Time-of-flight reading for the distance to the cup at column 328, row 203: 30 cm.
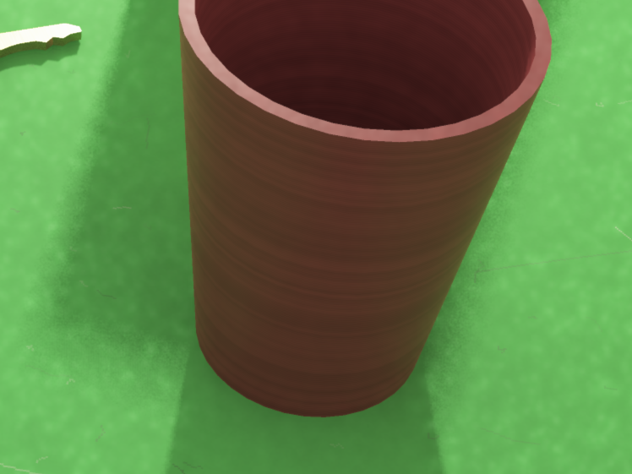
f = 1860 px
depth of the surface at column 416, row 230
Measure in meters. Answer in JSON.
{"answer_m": 0.308}

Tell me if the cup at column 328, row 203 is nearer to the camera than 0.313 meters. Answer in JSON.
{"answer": true}

